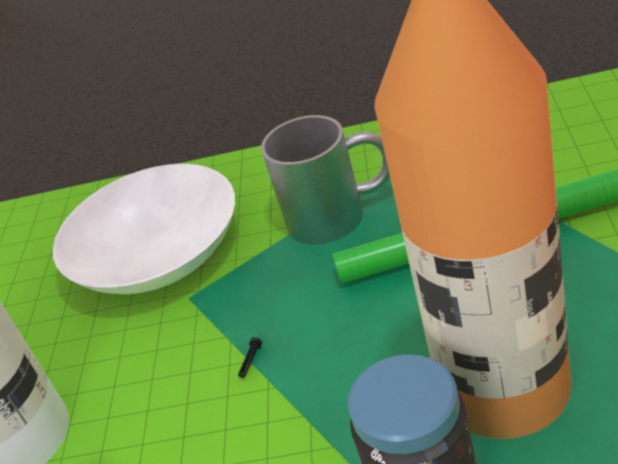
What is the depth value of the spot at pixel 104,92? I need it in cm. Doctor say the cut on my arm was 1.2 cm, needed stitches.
253.3
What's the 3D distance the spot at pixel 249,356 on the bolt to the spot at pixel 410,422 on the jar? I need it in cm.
22
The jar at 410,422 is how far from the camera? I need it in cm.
47.5
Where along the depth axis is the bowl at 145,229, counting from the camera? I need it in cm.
83.5
